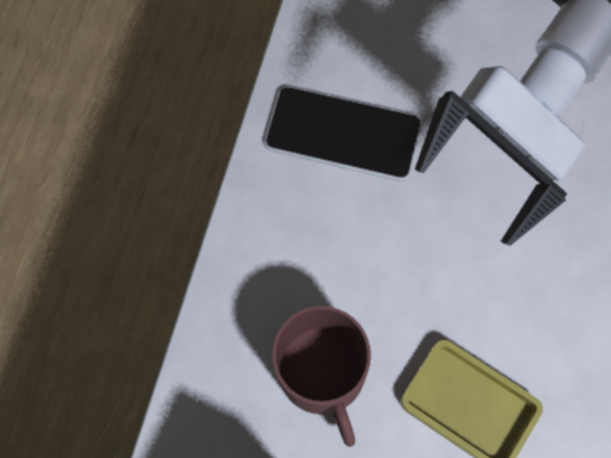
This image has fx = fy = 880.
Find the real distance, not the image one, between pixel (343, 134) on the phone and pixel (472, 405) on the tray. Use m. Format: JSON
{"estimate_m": 0.304}
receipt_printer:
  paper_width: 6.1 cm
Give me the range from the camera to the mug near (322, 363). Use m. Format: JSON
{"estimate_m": 0.861}
